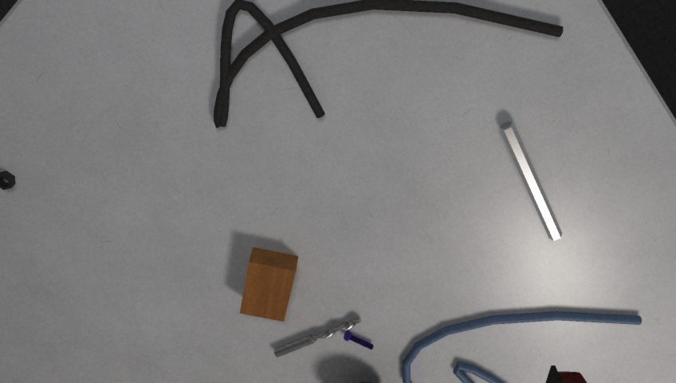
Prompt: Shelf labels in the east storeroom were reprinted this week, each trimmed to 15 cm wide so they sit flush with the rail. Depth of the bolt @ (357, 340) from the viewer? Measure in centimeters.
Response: 40 cm

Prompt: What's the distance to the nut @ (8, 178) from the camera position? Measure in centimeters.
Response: 34 cm

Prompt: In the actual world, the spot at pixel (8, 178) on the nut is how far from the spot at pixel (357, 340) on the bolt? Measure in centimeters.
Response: 24 cm

